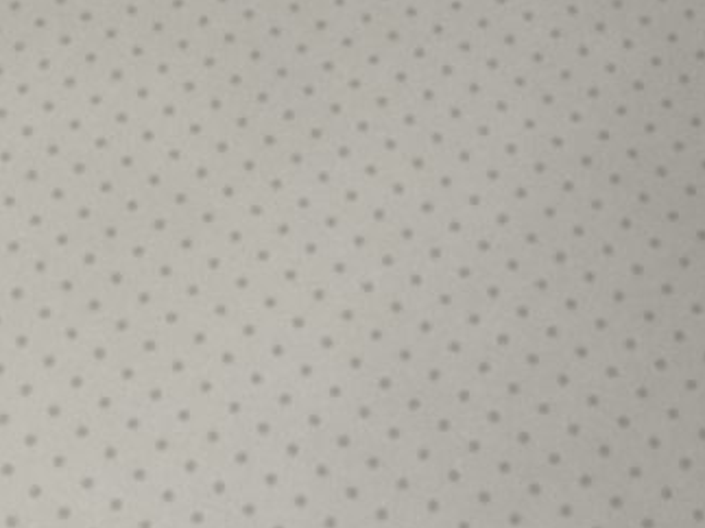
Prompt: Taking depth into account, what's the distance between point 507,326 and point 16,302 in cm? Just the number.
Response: 14.1

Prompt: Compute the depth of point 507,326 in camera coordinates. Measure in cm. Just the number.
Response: 22.8

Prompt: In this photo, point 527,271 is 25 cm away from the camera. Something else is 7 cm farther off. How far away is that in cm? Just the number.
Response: 32

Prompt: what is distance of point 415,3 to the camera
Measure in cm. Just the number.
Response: 27.8

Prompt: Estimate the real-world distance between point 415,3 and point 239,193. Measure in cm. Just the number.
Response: 8.9

